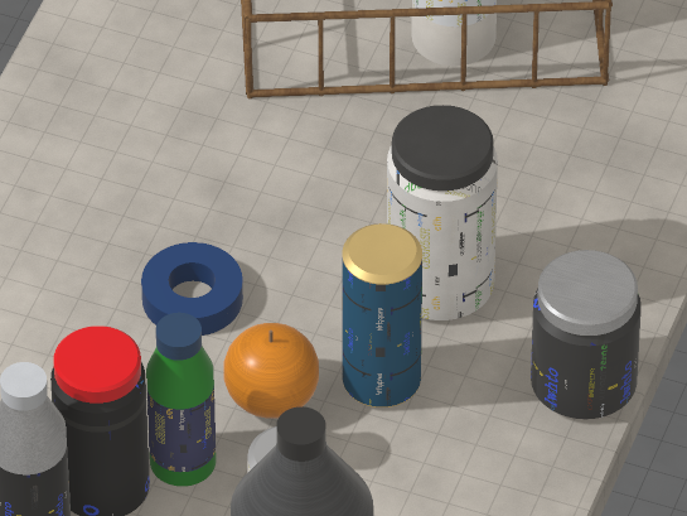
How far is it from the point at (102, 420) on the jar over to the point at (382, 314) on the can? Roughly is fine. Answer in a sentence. The straight-line distance between the point at (102, 420) on the jar and the point at (382, 314) on the can is 0.2 m.
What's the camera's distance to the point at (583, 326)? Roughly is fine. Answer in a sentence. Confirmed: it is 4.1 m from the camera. The distance from the camera to the point at (583, 326) is 4.1 m.
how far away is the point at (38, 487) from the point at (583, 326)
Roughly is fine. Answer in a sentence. The point at (583, 326) and the point at (38, 487) are 0.4 m apart.
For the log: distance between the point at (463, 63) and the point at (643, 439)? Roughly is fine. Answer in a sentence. The 3D distance between the point at (463, 63) and the point at (643, 439) comes to 0.9 m.
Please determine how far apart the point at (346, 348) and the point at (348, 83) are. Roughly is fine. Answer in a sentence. Between the point at (346, 348) and the point at (348, 83), the distance is 0.3 m.
